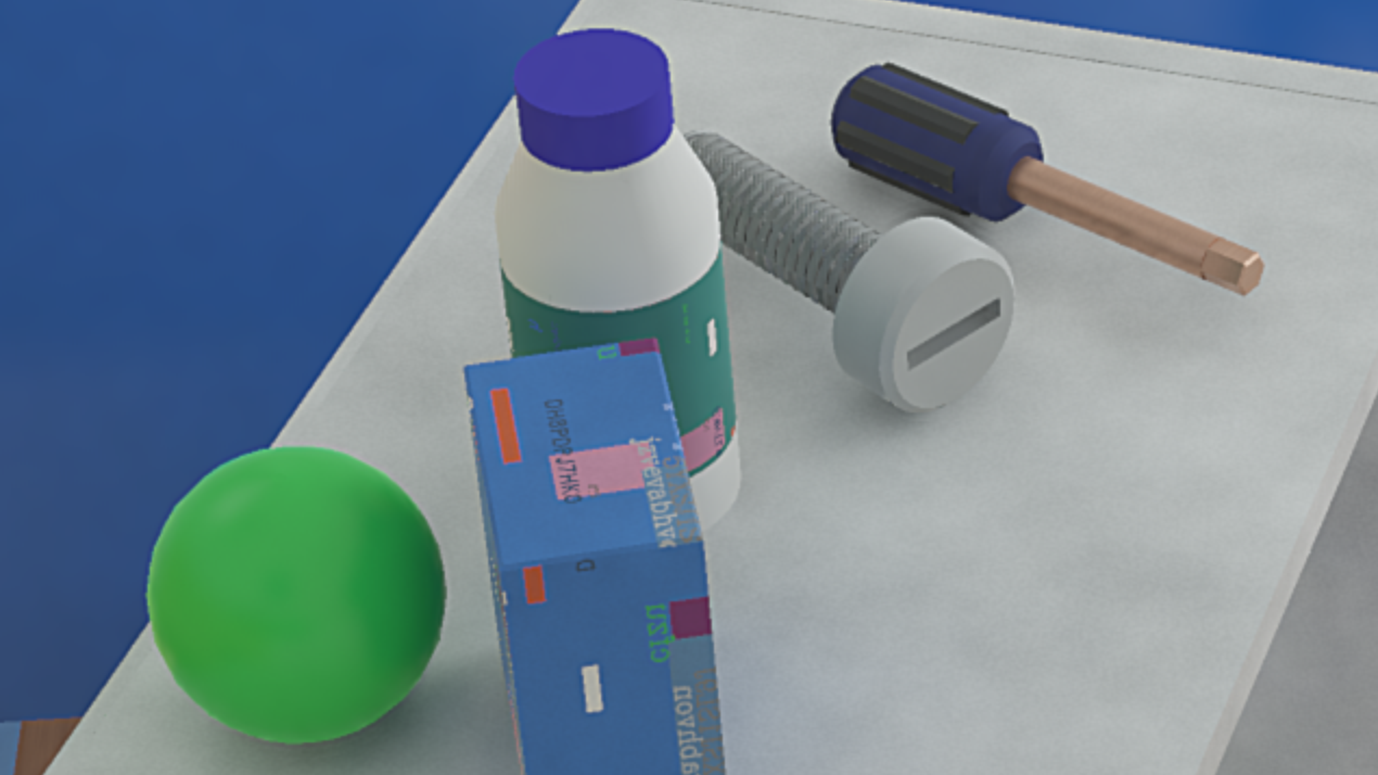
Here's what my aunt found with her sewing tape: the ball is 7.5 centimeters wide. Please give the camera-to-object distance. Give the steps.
Real size ≈ 7.5 cm, as given
Endpoints: (193, 699), (403, 488)
Apparent size = √((403 − 193)² + (699 − 488)²) = 298 px
Focal length ≈ 4920 px
Distance from the camera = focal length × real size / apparent size = 4920 × 7.5 / 298 = 123.8 cm
